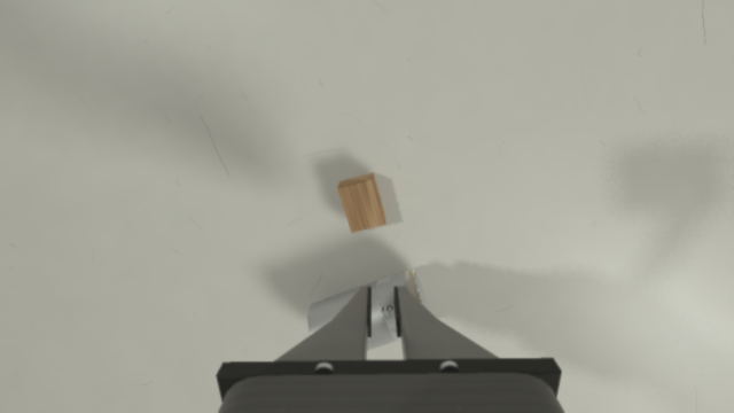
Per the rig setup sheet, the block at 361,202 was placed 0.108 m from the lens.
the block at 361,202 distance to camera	0.108 m.
